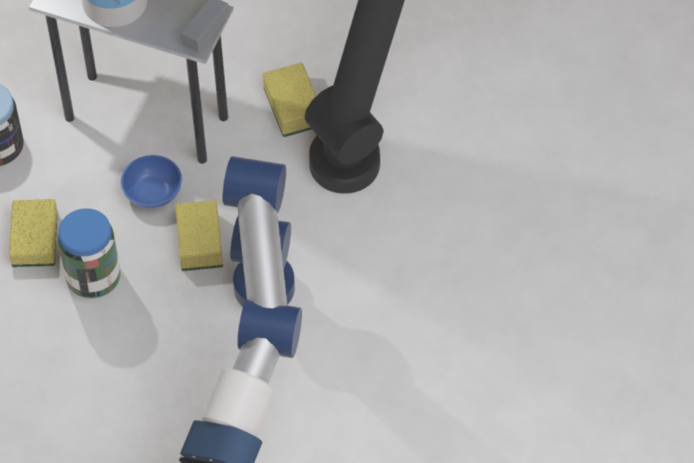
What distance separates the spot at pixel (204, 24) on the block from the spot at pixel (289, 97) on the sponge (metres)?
0.28
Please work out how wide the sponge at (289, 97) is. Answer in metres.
0.07
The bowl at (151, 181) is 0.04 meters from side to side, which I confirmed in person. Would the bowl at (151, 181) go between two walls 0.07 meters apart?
yes
